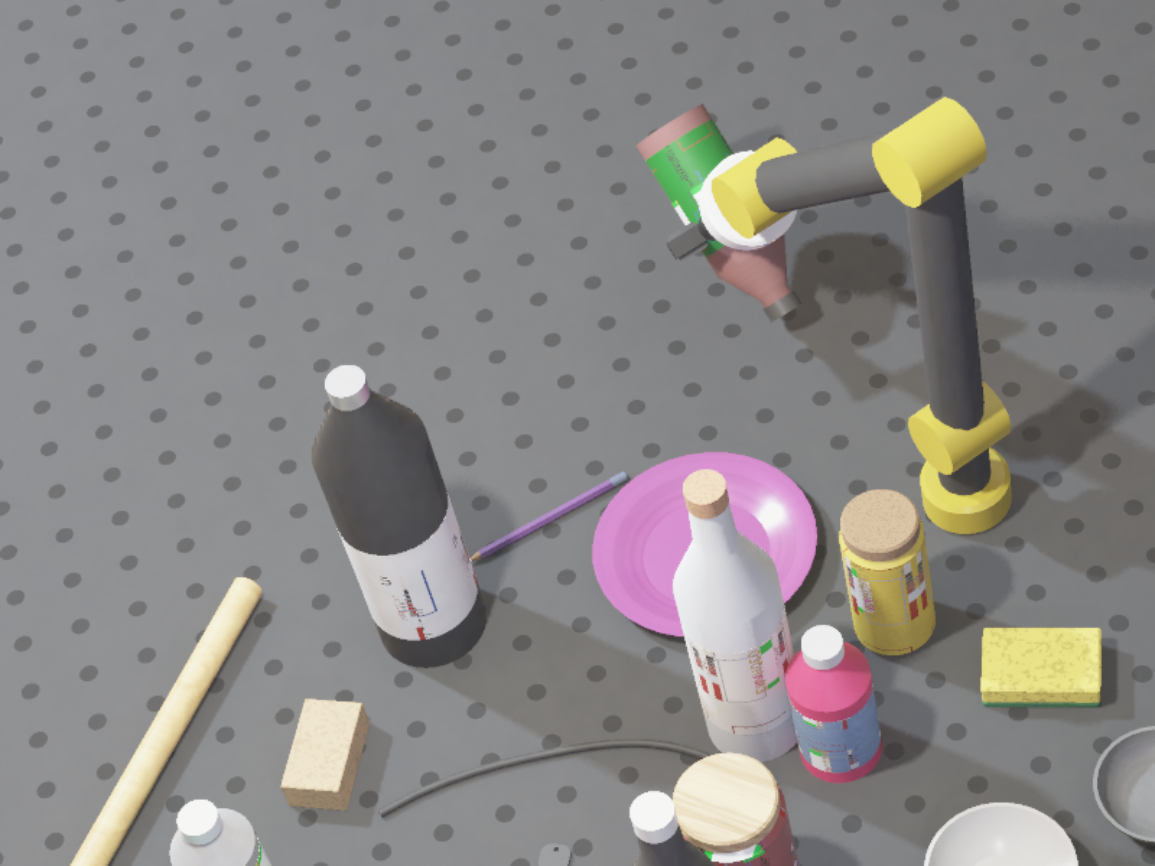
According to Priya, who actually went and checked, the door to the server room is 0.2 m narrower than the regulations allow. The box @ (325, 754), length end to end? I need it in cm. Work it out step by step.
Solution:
Distance ≈ 227.7 cm
Edges: (311, 807), (339, 701)
Span in pixels = √((339 − 311)² + (807 − 701)²) = 110 px
Focal length ≈ 2950 px
Actual span = distance × span in pixels ÷ focal length = 227.7 × 110 ÷ 2950 = 8.5 cm
